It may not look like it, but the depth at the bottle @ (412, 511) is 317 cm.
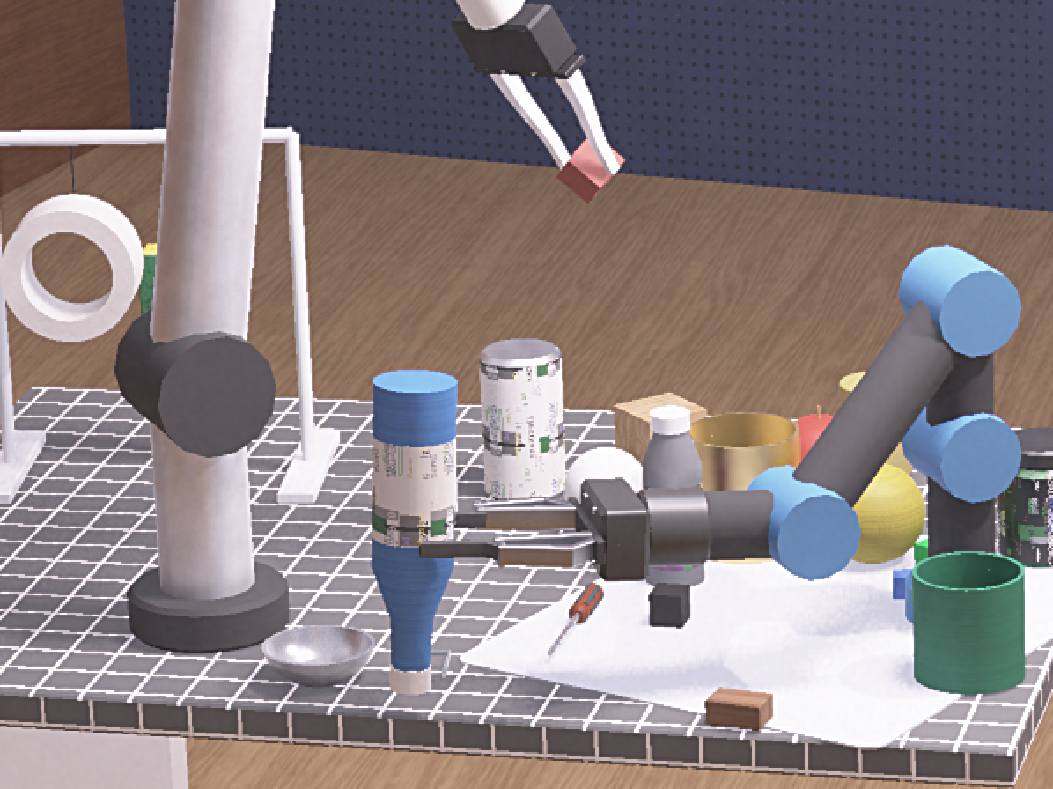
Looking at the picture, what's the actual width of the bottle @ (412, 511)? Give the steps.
Depth ≈ 317.0 cm (as stated)
Edges: (372, 531), (453, 532)
Apparent span = √((453 - 372)² + (532 - 531)²) = 81 px
Focal length ≈ 5240 px
Physical span = depth · apparent span / focal length = 317.0 · 81 / 5240 = 4.9 cm
